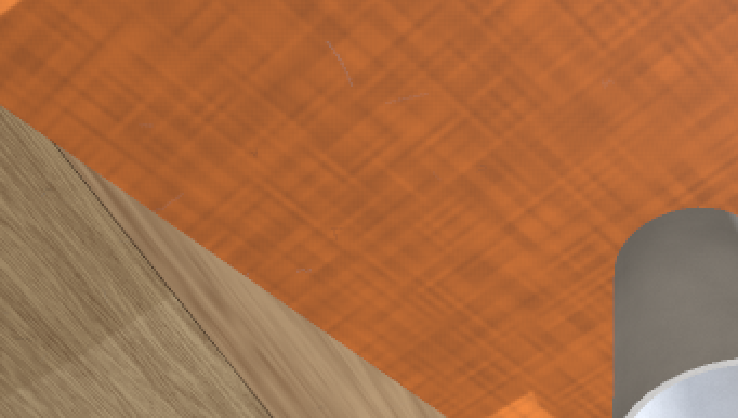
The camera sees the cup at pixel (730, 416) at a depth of 47.3 centimetres.
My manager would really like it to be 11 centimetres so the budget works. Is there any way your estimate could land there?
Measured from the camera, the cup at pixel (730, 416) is 47.3 centimetres away.
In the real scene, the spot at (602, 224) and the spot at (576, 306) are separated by 4.3 centimetres, point to point.
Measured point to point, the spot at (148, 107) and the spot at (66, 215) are 94.6 centimetres apart.
